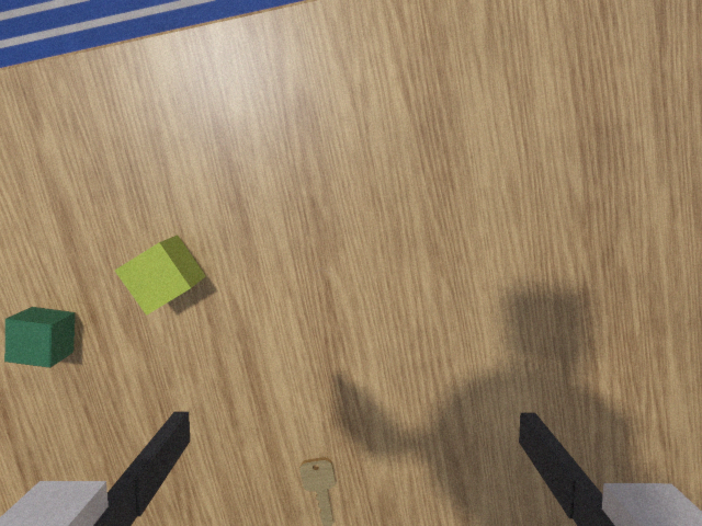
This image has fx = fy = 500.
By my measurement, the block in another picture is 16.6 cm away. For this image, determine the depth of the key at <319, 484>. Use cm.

31.2 cm.

